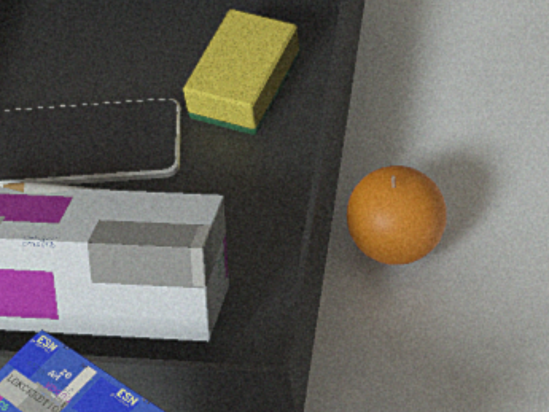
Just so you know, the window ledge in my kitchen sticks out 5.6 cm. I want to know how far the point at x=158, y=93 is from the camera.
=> 143.3 cm.
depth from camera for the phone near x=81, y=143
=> 139.9 cm.
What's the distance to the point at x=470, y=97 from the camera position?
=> 140.2 cm.
